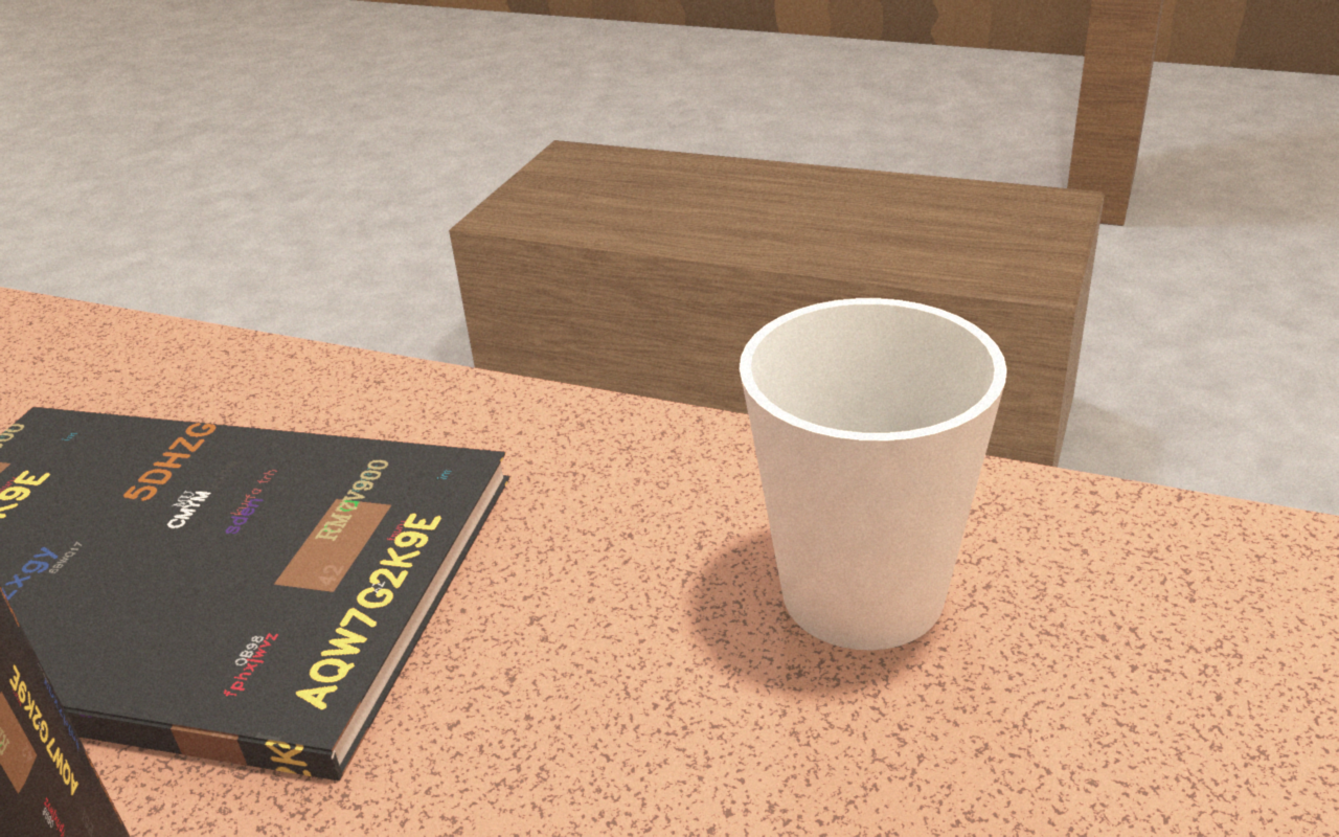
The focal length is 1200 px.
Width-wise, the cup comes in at 62 millimetres.
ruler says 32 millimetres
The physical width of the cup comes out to 32 millimetres.
